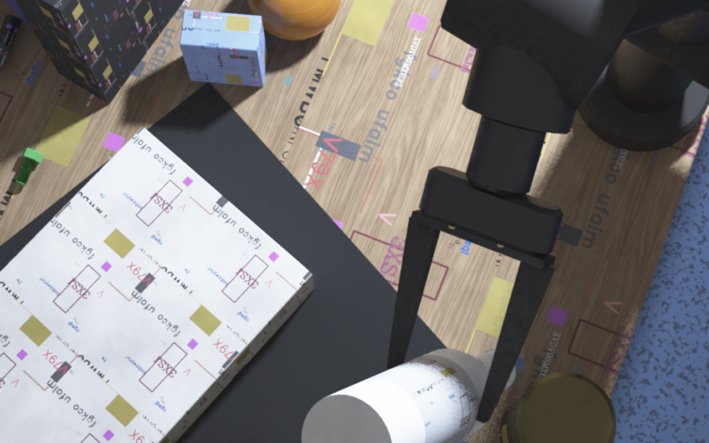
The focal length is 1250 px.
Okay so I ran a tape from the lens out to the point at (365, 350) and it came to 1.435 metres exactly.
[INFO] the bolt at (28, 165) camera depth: 1.473 metres.
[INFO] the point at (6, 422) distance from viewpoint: 1.327 metres.
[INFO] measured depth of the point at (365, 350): 1.435 metres.
